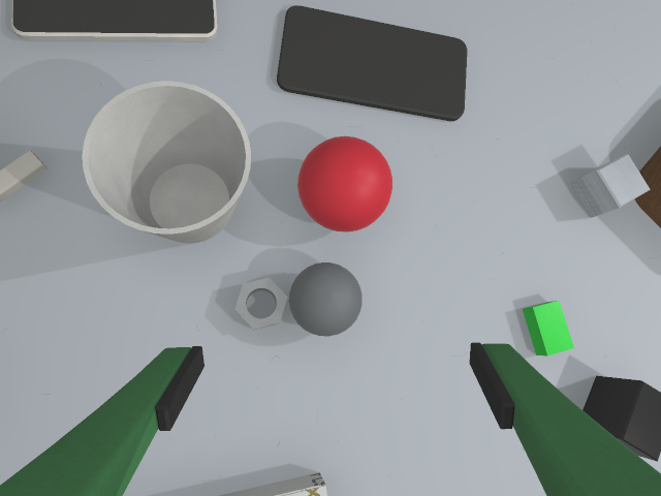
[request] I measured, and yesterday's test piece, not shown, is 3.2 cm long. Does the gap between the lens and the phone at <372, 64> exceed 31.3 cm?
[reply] yes
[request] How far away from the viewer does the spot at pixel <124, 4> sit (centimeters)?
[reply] 35.4 cm
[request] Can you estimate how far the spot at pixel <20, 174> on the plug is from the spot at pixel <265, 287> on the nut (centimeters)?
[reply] 18.4 cm
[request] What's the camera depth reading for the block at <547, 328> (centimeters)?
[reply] 35.2 cm
